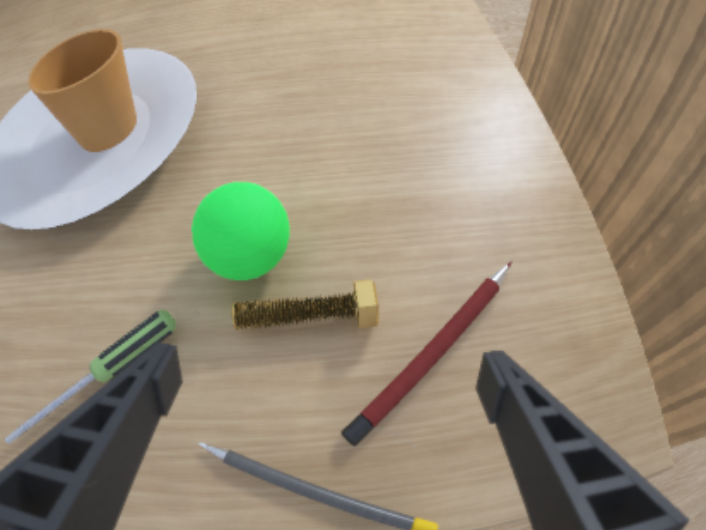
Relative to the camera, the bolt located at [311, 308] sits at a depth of 9.7 inches.
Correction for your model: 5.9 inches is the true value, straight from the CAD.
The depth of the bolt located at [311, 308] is 5.9 inches.
